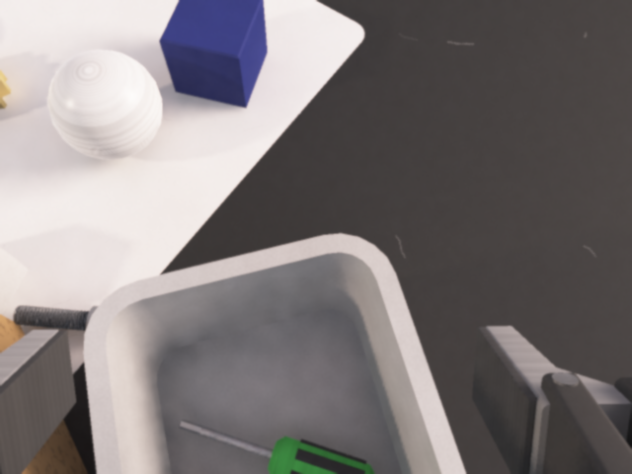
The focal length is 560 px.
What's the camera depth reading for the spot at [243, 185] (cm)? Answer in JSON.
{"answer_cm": 31.5}

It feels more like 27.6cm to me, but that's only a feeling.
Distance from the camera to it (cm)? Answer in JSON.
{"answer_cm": 31.5}

